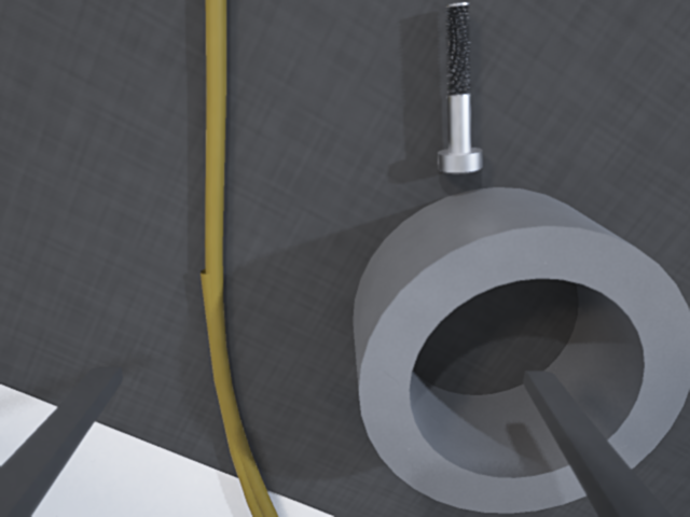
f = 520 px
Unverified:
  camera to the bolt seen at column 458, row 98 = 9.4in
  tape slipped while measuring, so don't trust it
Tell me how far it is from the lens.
6.8in from the camera.
